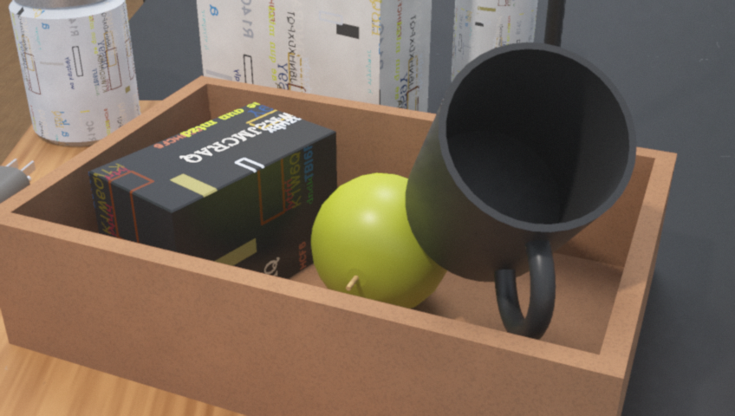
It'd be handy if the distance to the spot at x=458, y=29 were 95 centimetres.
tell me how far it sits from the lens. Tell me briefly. Approximately 71.5 centimetres.
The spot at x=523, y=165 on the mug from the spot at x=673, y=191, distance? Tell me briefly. Around 20.5 centimetres, point to point.
